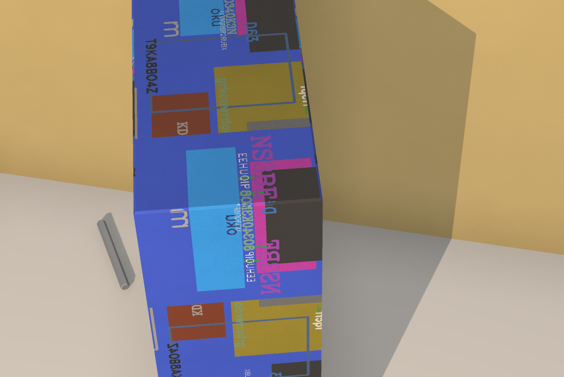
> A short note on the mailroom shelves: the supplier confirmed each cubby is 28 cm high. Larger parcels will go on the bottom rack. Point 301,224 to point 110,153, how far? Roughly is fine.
27 cm.
